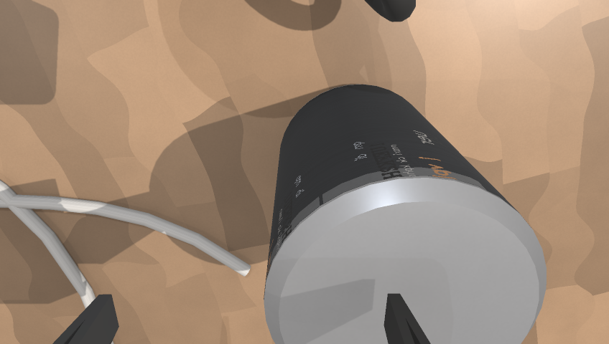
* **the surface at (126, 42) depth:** 18cm.
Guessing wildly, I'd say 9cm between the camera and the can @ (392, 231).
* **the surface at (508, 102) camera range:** 20cm.
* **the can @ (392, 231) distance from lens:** 10cm.
